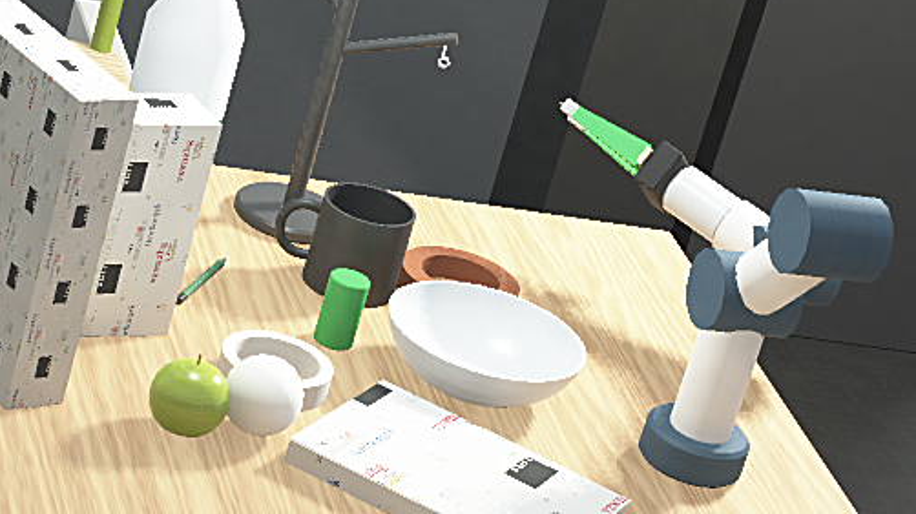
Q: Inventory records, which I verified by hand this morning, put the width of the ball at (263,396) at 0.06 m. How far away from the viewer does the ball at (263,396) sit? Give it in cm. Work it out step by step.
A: Actual span = 6.0 cm (given)
Edges: (230, 395), (301, 395)
Apparent span = 301 - 230 = 71 px
Focal length: about 3160 px
Depth = focal length * actual span / apparent span = 3160 * 6.0 / 71 = 267.0 cm
